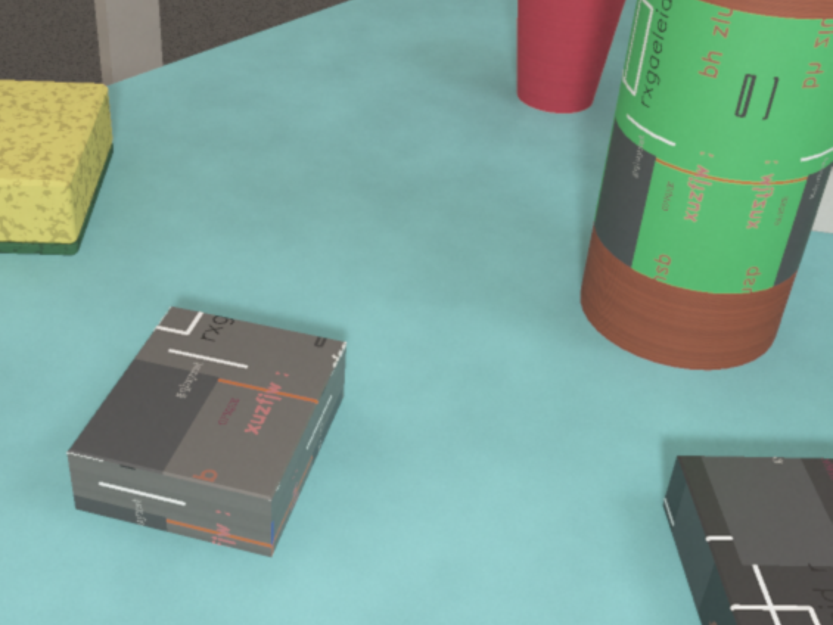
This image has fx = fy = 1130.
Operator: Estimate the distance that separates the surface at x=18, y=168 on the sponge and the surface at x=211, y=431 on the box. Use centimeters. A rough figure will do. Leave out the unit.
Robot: 19
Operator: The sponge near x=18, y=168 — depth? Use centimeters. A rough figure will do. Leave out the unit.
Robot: 51
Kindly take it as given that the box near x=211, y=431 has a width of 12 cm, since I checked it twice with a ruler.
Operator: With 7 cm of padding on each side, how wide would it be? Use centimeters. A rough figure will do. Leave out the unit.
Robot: 26
